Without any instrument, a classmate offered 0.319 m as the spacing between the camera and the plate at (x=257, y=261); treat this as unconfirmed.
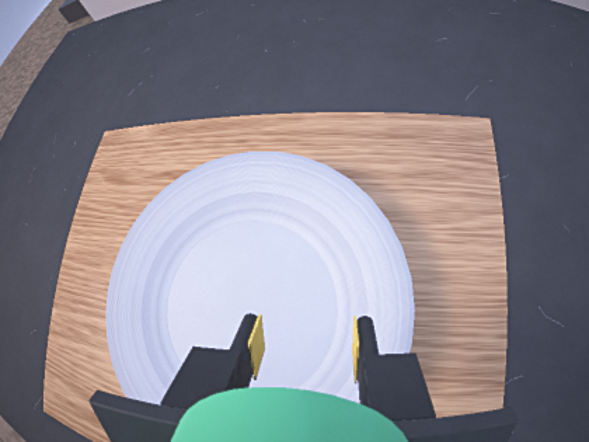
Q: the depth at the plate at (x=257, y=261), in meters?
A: 0.247
